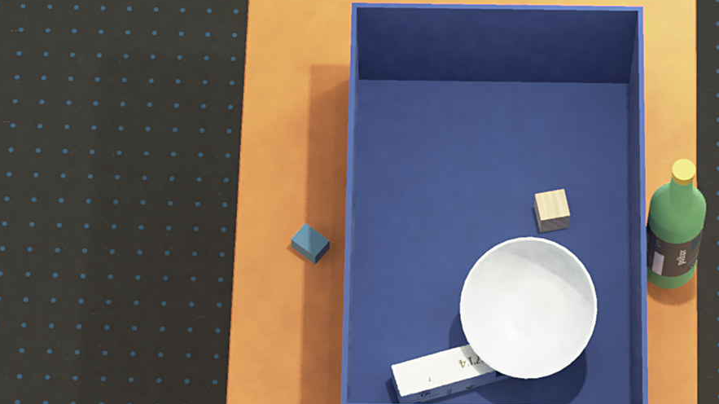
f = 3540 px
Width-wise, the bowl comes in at 0.6 feet.
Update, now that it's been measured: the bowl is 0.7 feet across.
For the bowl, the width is 0.7 feet.
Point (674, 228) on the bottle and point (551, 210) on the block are 0.9 feet apart.
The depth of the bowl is 18.2 feet.
